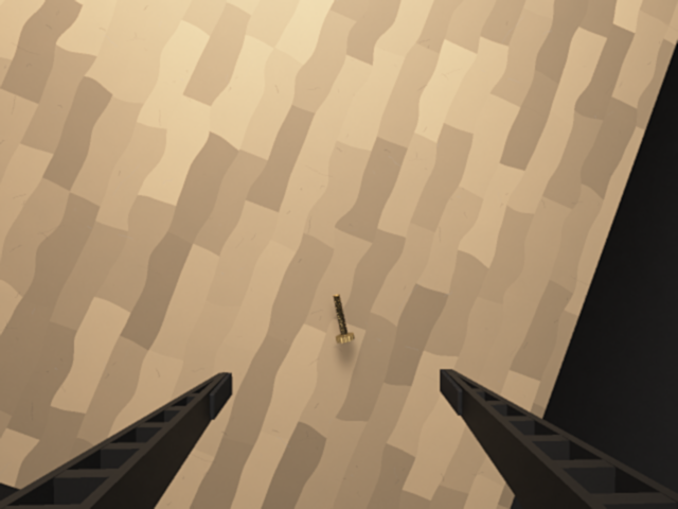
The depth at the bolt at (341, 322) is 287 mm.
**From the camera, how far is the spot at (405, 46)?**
The depth is 308 mm.

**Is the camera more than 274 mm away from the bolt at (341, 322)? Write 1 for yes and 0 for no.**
1

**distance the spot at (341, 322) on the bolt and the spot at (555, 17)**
357 mm

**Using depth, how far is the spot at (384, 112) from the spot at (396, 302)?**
I get 175 mm.

